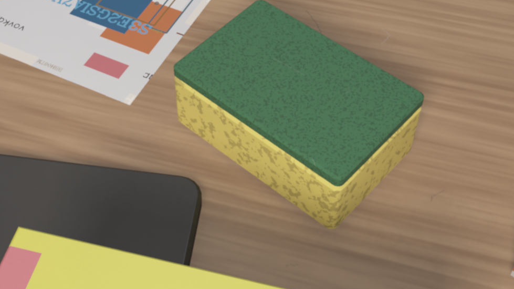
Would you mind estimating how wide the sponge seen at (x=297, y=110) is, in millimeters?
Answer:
65 millimeters
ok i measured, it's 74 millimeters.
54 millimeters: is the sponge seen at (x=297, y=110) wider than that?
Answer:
yes
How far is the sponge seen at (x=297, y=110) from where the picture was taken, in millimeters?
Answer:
372 millimeters
